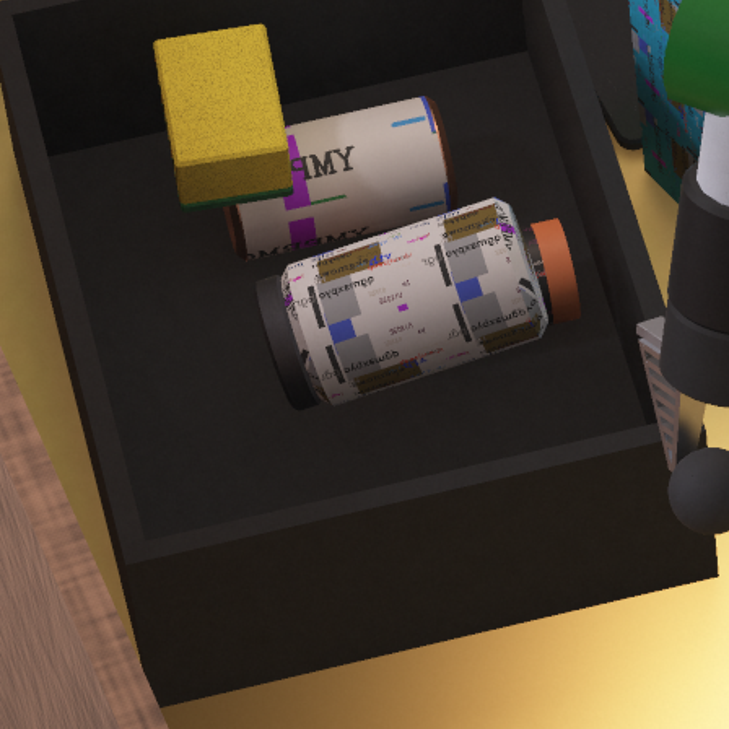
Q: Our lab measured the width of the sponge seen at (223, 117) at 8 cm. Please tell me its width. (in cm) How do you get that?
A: Physical size ≈ 8.0 cm (given)
There's nothing to calculate: the width is 8.0 cm.
